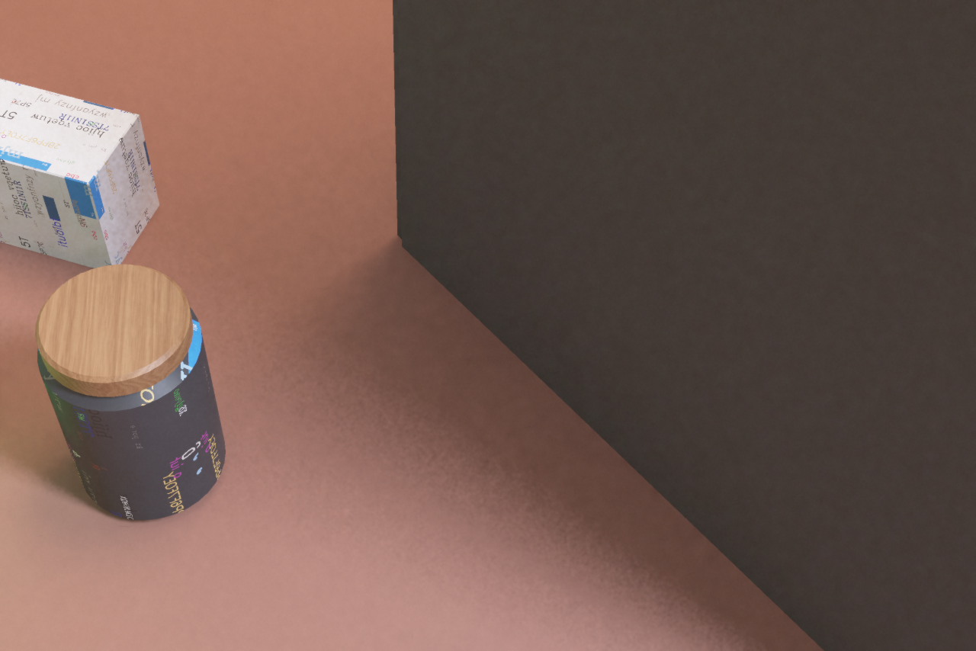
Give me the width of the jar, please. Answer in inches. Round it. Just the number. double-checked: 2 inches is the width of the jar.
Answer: 2
